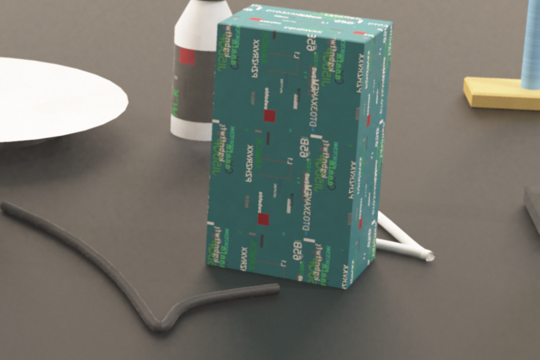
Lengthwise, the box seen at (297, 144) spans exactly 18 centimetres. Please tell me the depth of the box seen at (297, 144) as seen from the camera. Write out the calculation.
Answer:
Actual size = 18.0 cm (your figure)
Edges: (285, 278), (306, 11)
Size in the image = √((306 - 285)² + (278 - 11)²) = 268 px
Focal length ≈ 1820 px
Depth = focal length · actual size / size in the image = 1820 · 18.0 / 268 = 122.2 cm
